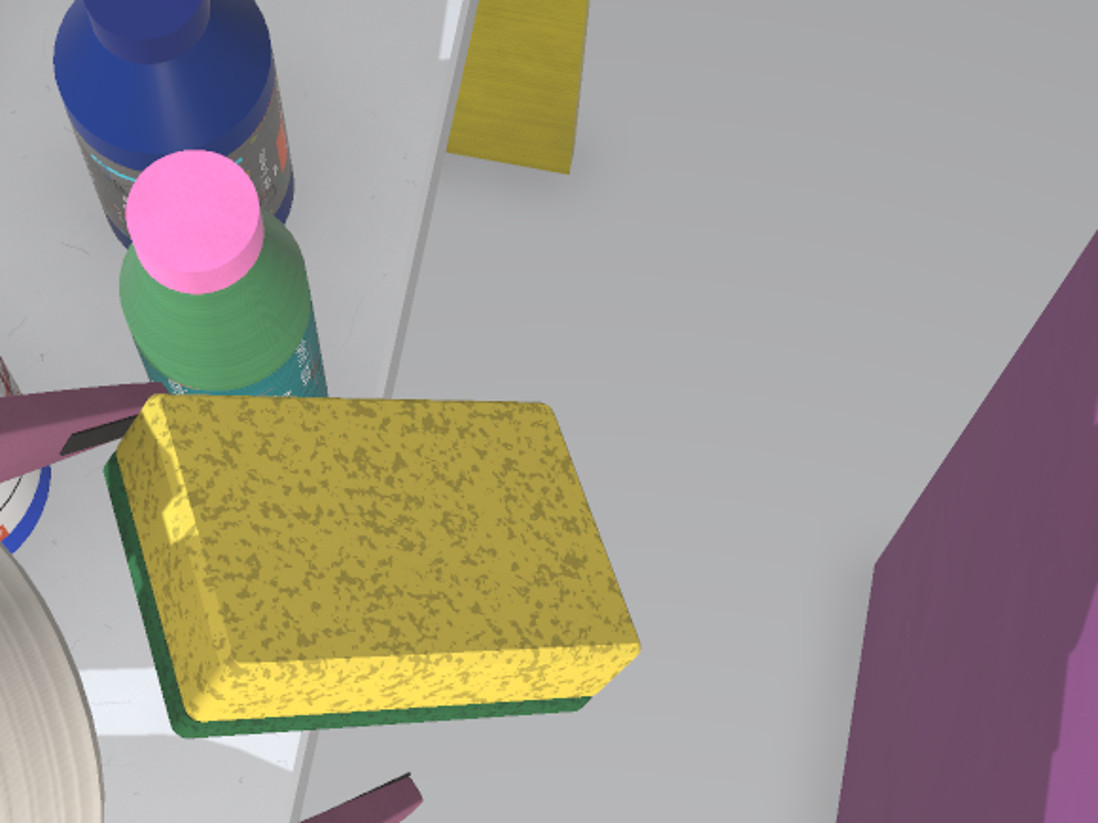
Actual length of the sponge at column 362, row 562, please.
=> 3.9 inches
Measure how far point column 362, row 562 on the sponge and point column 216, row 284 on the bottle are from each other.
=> 4.1 inches
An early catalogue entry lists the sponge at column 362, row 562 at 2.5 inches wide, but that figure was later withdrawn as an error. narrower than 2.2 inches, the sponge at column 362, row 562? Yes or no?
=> No
